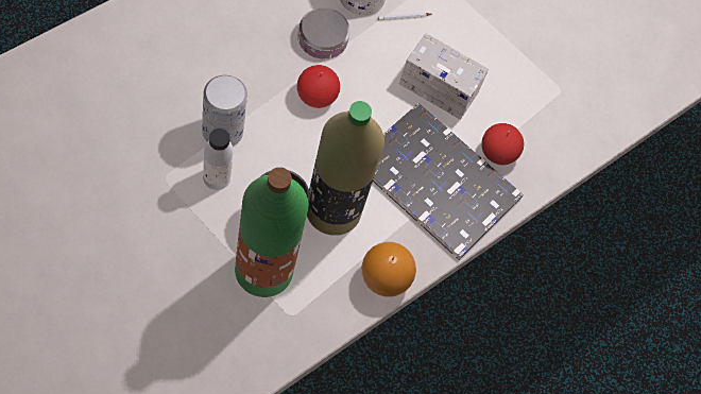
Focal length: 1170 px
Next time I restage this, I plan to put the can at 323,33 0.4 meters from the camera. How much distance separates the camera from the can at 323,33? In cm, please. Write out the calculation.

Real size ≈ 8.2 cm
Endpoints: (298, 28), (347, 38)
Apparent size = √((347 - 298)² + (38 - 28)²) = 50 px
Depth = focal length × real size / apparent size = 1170 × 8.2 / 50 = 191.9 cm
